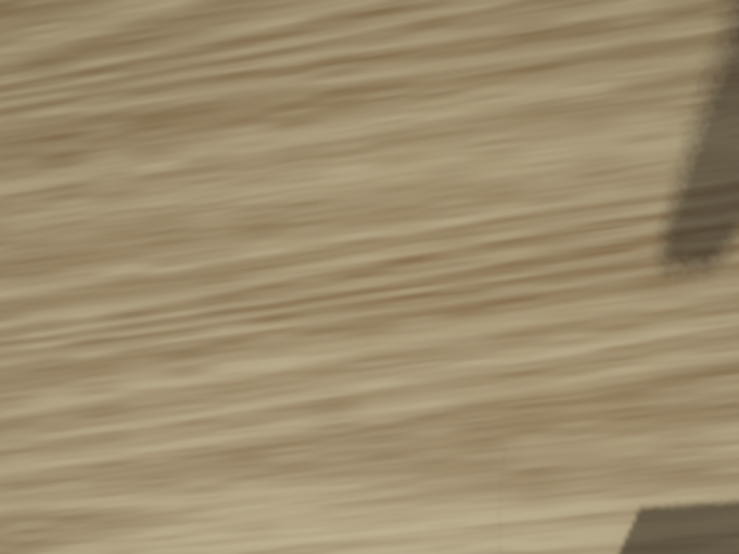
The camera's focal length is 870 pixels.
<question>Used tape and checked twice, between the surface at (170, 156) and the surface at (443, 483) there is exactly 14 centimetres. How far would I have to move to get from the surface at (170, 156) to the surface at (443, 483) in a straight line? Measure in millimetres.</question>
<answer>140</answer>
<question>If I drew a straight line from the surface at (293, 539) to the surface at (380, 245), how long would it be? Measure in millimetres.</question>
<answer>102</answer>
